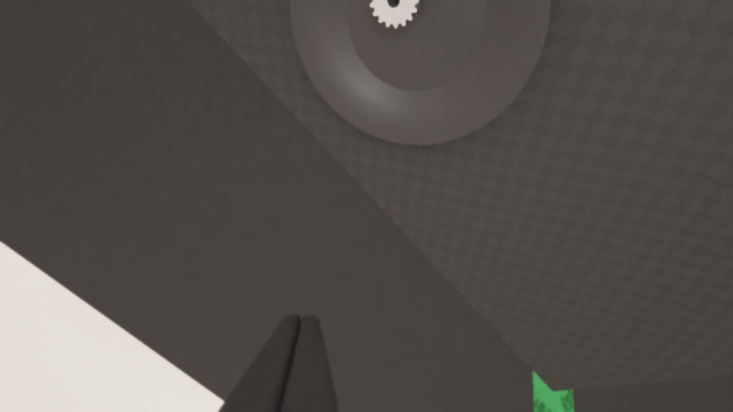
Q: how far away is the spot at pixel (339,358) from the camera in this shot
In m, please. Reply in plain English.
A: In camera coordinates, the spot at pixel (339,358) has a depth of 2.575m.
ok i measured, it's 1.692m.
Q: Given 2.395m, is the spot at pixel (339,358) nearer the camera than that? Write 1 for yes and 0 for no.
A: 1
